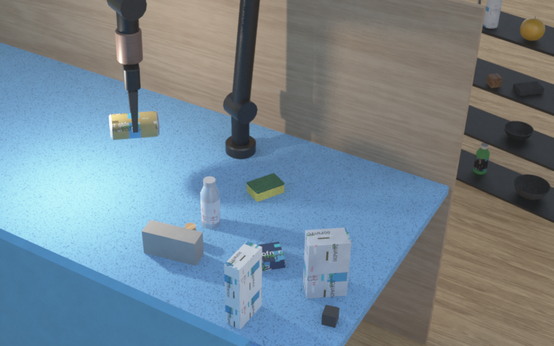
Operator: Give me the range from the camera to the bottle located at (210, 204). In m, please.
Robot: Around 2.01m
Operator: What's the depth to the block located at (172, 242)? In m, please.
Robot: Around 1.93m
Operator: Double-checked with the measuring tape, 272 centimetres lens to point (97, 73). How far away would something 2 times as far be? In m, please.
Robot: 5.44m
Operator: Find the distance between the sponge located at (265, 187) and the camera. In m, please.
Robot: Around 2.15m
